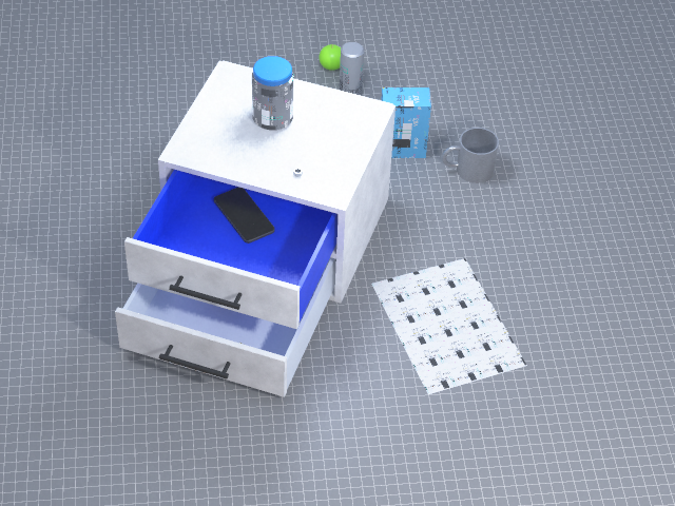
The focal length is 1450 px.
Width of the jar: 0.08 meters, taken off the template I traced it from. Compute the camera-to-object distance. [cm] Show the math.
True size ~ 8.0 cm, as given
Endpoints: (252, 93), (292, 93)
Size in pixels = 292 - 252 = 40 px
Depth = focal length * true size / size in pixels = 1450 * 8.0 / 40 = 290.0 cm
